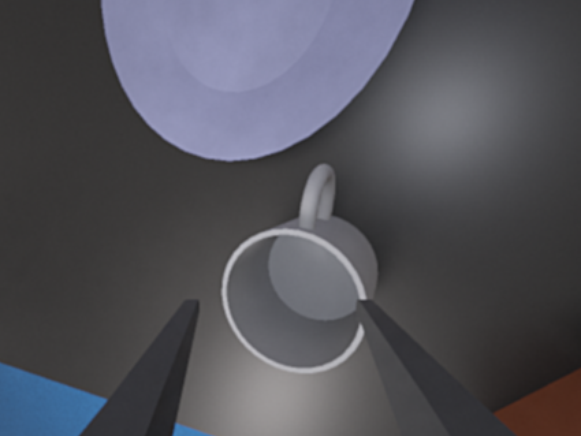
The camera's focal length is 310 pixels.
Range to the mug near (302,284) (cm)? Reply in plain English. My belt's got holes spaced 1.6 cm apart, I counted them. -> Close to 25.4 cm.
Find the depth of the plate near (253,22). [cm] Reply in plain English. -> It's about 24.1 cm away.
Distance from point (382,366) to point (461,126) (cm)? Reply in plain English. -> My estimate is 16.1 cm.
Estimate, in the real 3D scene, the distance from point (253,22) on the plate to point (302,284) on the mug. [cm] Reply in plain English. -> roughly 20 cm
